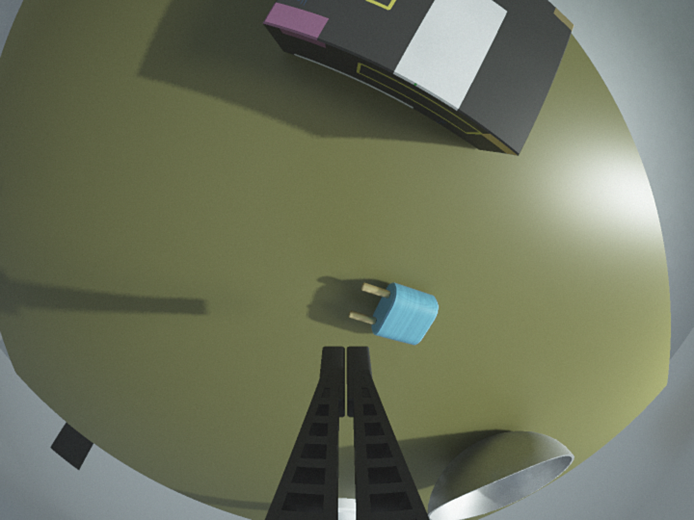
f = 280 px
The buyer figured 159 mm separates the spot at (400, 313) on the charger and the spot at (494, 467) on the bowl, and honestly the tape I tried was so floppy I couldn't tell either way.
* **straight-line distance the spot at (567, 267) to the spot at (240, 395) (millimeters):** 272
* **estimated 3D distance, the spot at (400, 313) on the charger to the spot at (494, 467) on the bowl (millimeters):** 195
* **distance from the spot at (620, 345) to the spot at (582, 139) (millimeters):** 253
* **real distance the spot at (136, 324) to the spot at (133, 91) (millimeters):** 167
